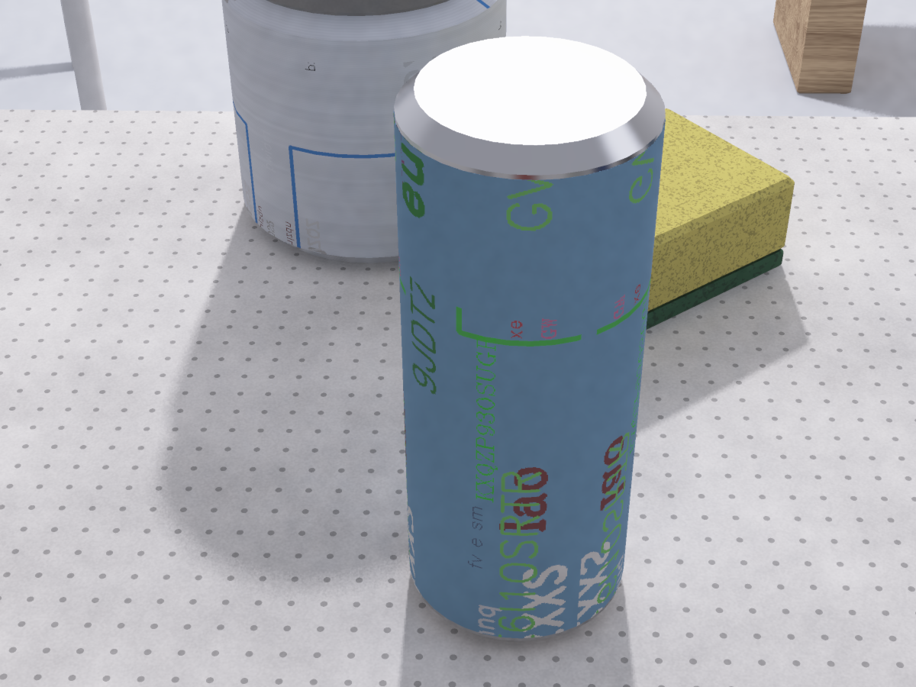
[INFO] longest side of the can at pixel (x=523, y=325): 14 centimeters
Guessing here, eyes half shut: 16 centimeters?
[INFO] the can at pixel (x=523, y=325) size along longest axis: 14 centimeters
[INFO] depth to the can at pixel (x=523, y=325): 28 centimeters
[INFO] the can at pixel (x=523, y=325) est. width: 5 centimeters
